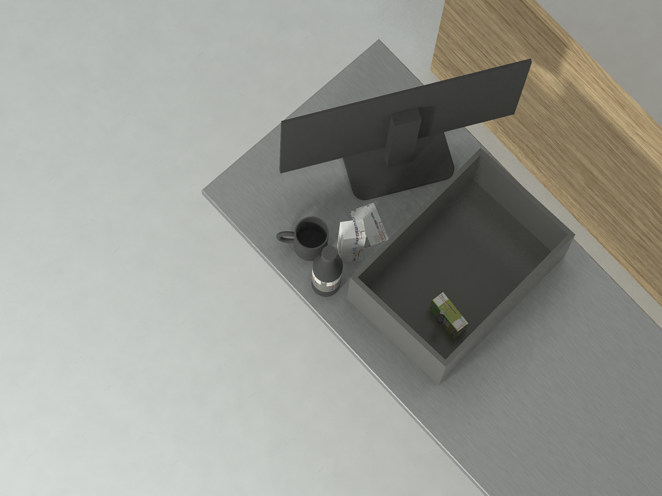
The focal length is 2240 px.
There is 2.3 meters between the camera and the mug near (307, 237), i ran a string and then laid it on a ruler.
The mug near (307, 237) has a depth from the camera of 2.3 meters.
